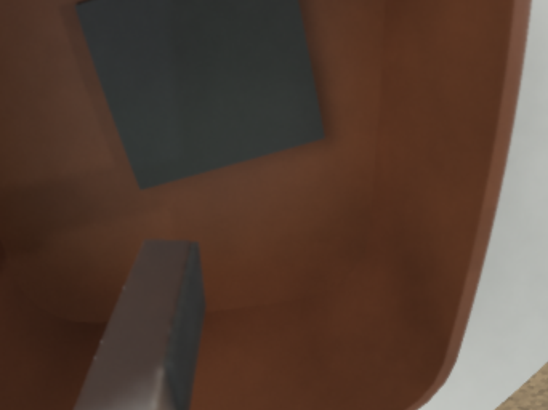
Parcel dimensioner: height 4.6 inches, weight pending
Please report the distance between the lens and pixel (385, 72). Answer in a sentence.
Measured from the camera, pixel (385, 72) is 5.9 inches away.
